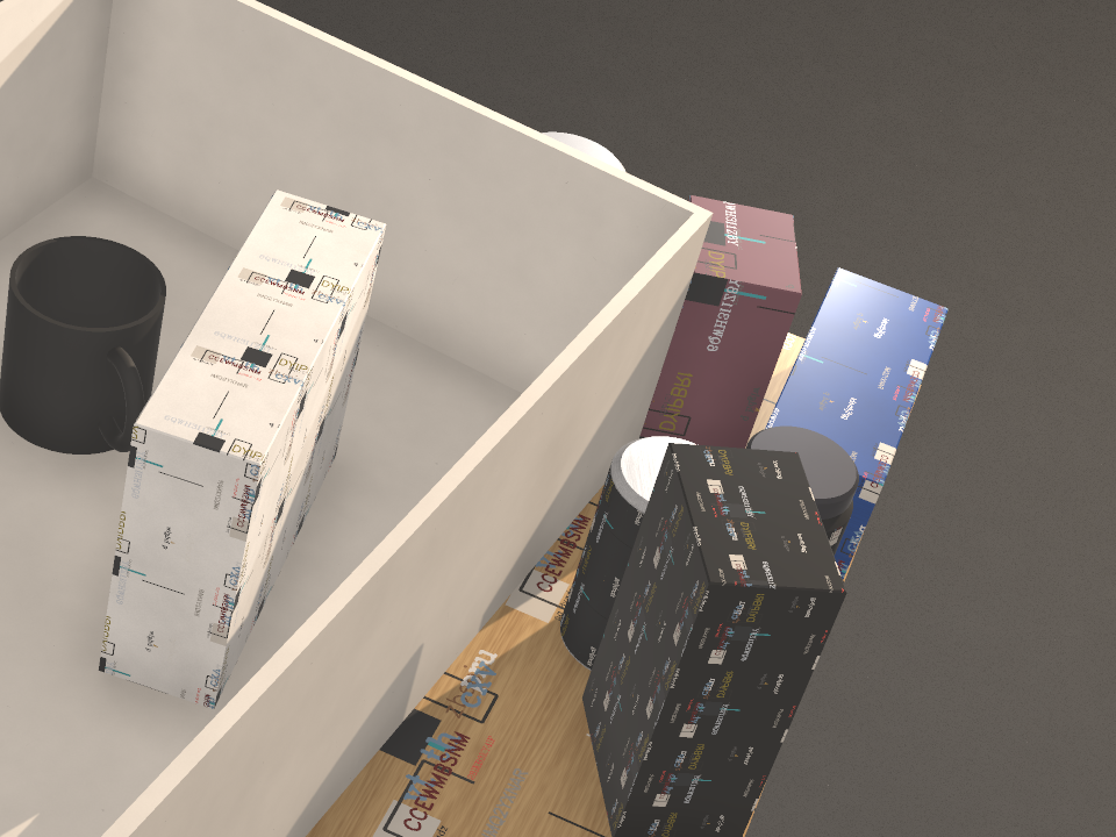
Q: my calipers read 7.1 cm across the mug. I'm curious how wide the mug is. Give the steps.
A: True size = 7.1 cm (from the question)
Answer: 7.1 cm
